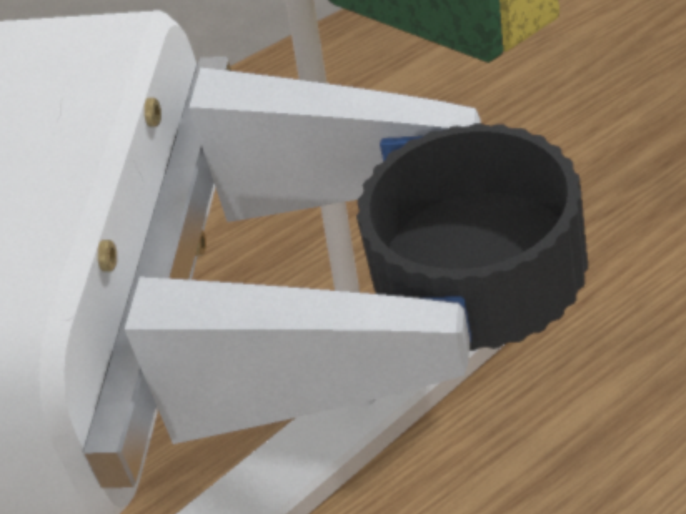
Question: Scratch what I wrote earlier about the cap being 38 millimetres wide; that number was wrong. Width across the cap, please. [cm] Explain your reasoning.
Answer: Depth ≈ 23.8 cm
Edge pixels: (364, 248), (583, 226)
Span in the image = √((583 - 364)² + (248 - 226)²) = 220 px
Focal length ≈ 1510 px
Actual span = depth · span in the image / focal length = 23.8 · 220 / 1510 = 3.5 cm
